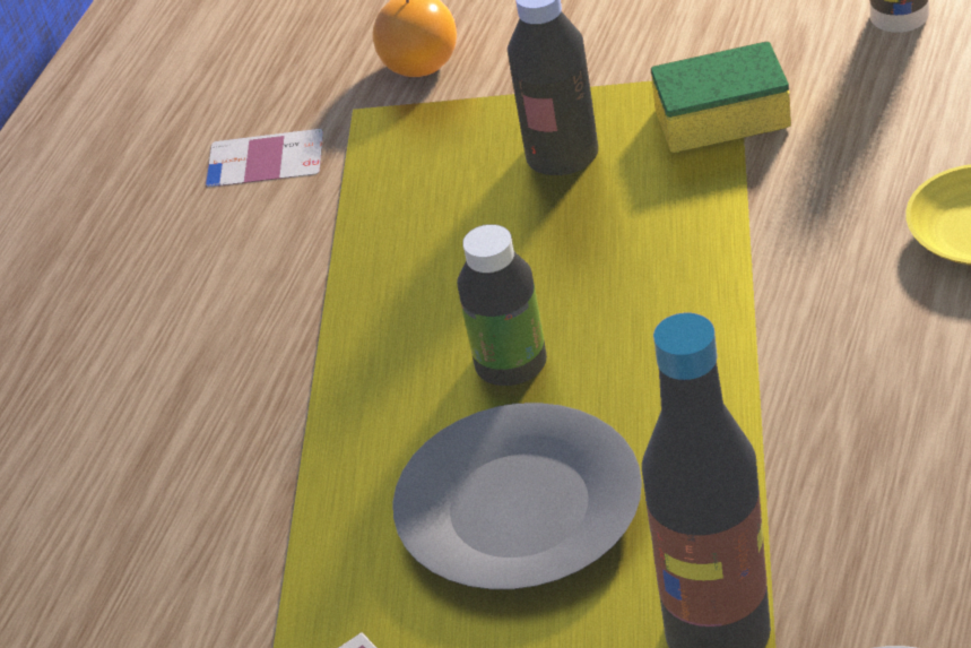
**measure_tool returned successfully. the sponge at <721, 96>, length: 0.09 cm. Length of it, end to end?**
It looks closer to 0.09 m, so I'd double-check that 0.09 cm.

